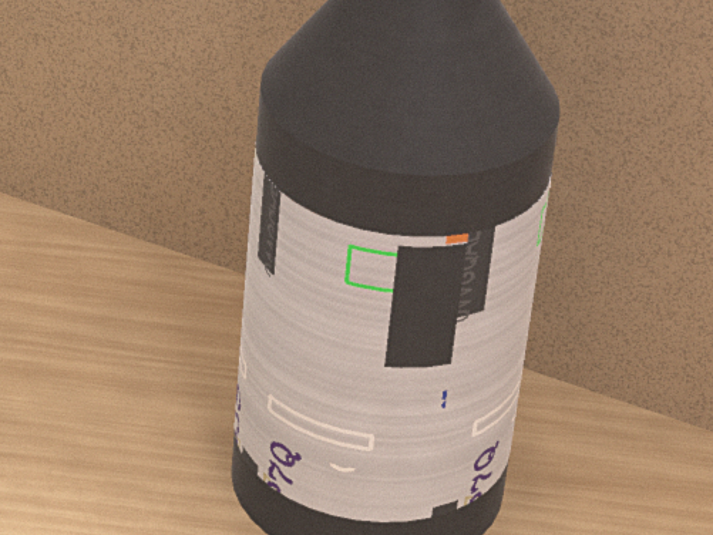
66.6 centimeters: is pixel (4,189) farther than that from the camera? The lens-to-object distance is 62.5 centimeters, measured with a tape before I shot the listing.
No
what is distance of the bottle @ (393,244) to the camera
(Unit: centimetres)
~47.5 centimeters
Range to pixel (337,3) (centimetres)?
~47.7 centimeters
